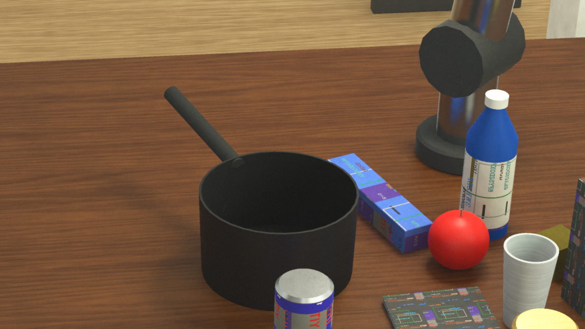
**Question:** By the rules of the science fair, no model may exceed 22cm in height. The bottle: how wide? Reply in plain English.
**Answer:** The true width of the bottle is 7cm.

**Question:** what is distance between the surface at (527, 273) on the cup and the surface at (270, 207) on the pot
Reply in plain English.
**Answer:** The distance from the surface at (527, 273) on the cup to the surface at (270, 207) on the pot is 39cm.

